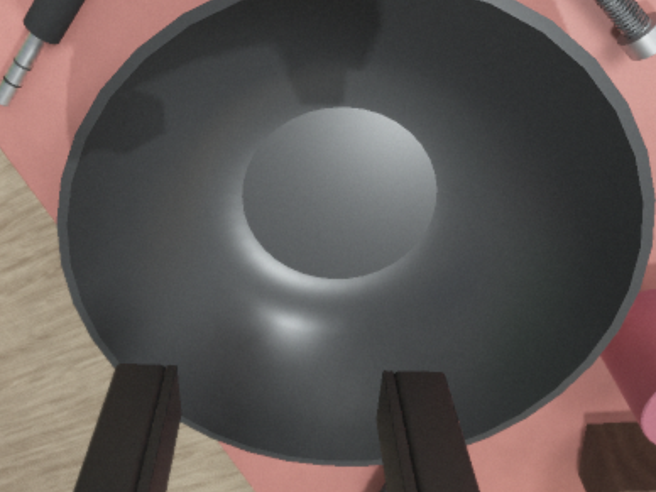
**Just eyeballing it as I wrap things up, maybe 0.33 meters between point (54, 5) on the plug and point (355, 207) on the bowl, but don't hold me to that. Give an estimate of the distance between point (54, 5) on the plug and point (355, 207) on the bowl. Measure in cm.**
11.8 centimeters

